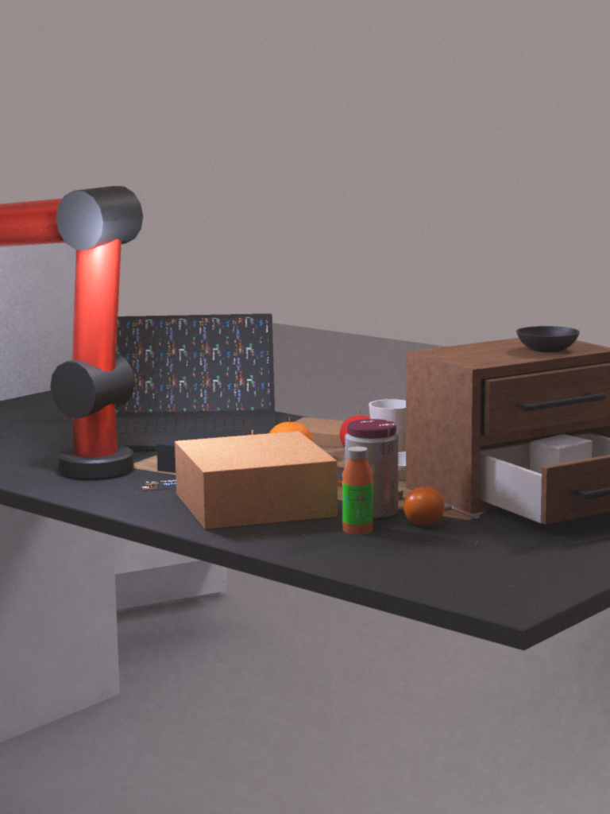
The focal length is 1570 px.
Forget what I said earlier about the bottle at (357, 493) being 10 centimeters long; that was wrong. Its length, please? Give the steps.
Depth ≈ 240.0 cm
Endpoints: (357, 447), (357, 533)
Size in pixels = 533 - 447 = 86 px
Actual size = depth × size in pixels / focal length = 240.0 × 86 / 1570 = 13.1 cm
